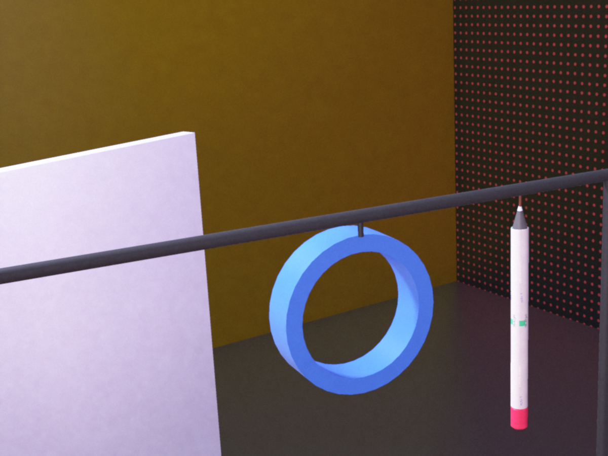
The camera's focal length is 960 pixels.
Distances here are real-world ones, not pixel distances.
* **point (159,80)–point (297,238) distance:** 0.92 m
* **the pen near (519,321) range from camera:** 0.6 m
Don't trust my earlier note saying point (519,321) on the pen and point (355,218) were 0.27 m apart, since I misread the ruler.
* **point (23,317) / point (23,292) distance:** 0.03 m
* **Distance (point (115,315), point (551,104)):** 3.14 m
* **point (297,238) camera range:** 4.06 m
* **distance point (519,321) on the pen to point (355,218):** 0.14 m
